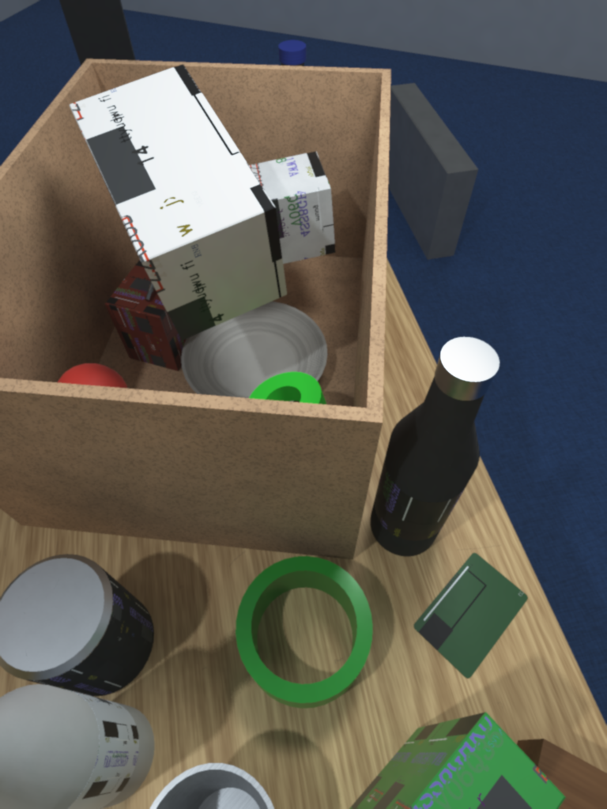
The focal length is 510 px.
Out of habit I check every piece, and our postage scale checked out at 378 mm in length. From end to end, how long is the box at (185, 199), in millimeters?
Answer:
about 189 mm
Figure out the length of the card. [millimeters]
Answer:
about 85 mm
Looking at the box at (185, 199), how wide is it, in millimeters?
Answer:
about 92 mm
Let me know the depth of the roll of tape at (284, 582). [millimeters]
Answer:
about 400 mm
